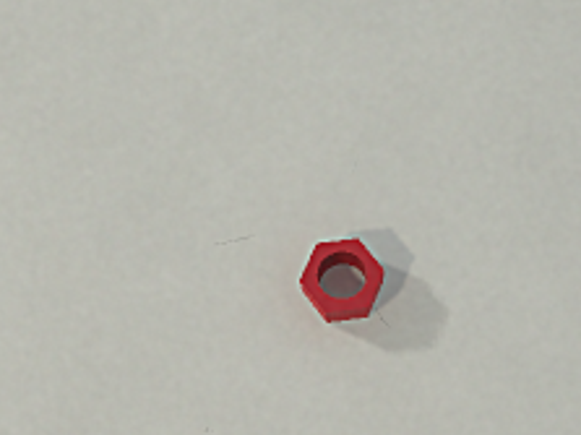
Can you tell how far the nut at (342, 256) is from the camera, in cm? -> 20.9 cm
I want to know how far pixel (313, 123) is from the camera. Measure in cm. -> 23.3 cm
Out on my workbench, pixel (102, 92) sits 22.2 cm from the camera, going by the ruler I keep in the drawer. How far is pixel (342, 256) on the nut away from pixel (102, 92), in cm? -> 8 cm
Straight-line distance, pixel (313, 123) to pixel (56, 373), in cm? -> 9 cm
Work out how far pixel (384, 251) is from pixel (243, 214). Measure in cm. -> 3.7 cm
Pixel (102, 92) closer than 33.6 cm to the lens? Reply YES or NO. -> YES
